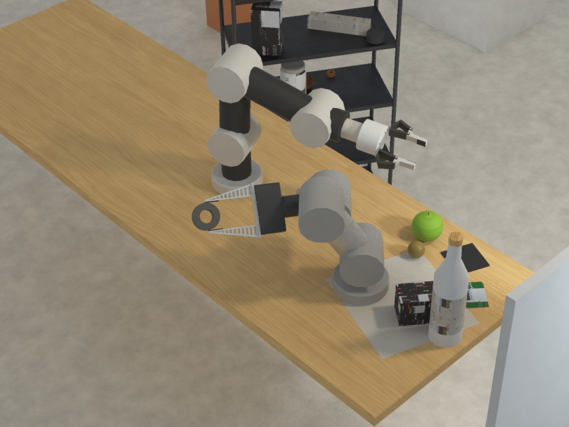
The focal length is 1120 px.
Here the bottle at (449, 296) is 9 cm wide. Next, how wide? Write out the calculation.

True size = 9.0 cm (from the question)
No estimate is needed, so the answer is 9.0 cm.
